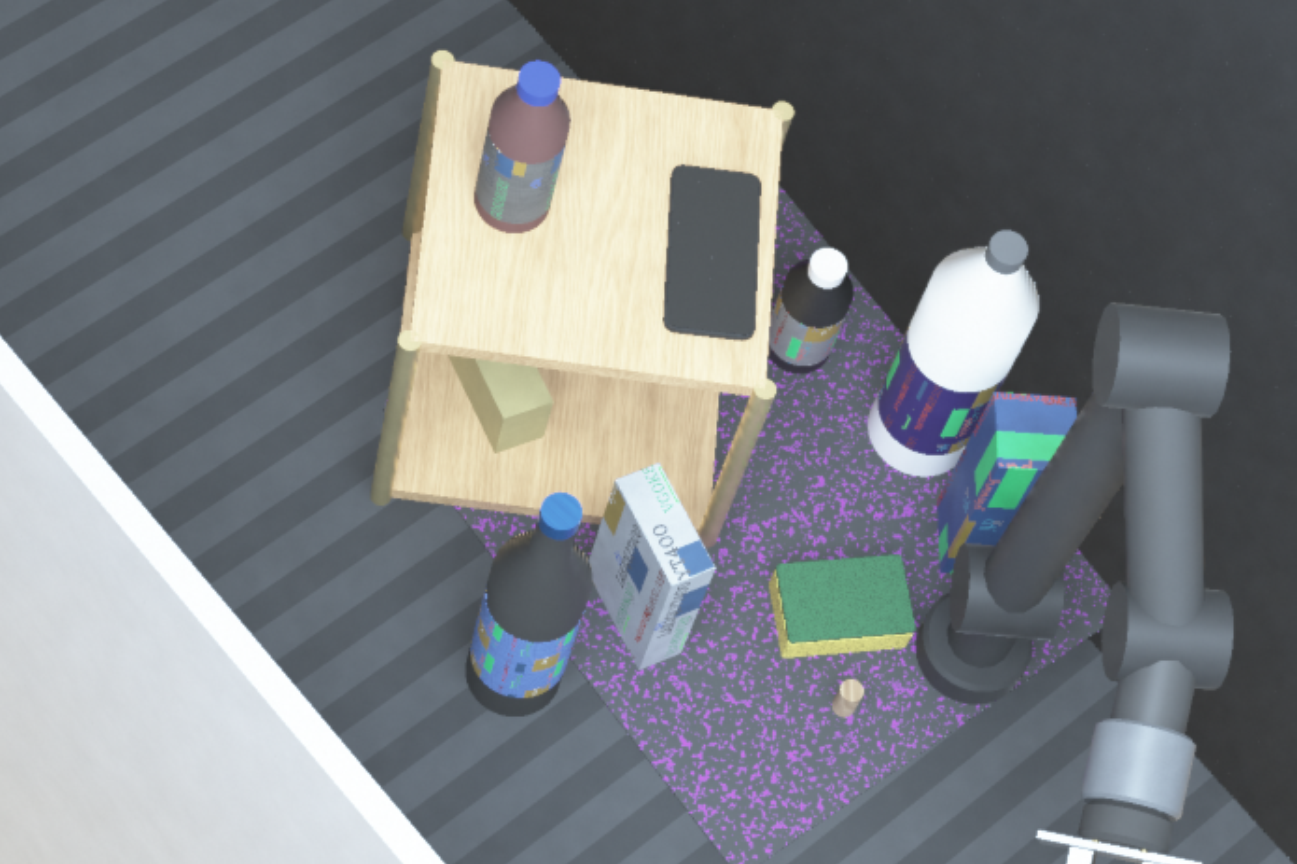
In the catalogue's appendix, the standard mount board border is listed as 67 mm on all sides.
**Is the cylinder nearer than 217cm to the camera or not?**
no

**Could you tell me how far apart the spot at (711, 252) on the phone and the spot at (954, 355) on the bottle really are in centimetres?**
22

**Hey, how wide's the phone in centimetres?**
7

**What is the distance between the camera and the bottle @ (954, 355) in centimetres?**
265

